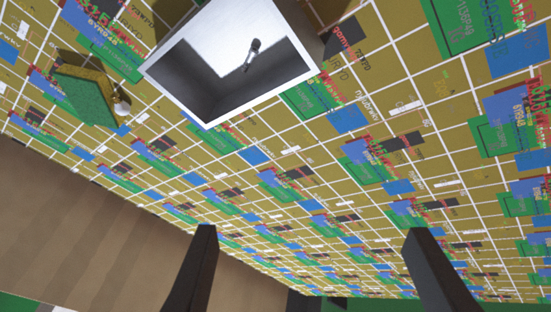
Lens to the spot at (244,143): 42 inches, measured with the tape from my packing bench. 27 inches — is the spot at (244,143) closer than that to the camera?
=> no
